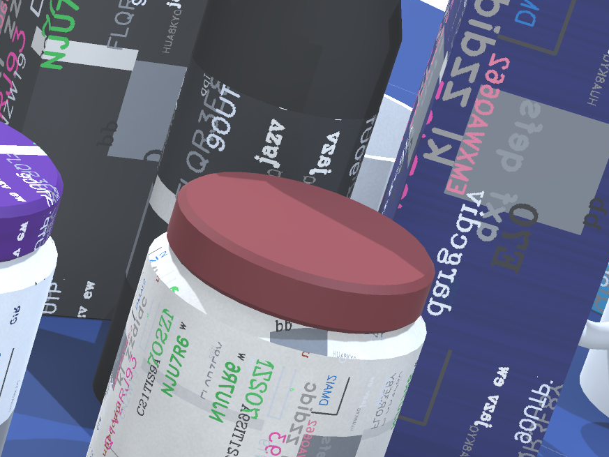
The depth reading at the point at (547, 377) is 0.789m.
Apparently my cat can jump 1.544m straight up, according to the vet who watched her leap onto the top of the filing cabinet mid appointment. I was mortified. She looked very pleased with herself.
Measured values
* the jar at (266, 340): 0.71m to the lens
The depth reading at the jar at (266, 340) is 0.71m.
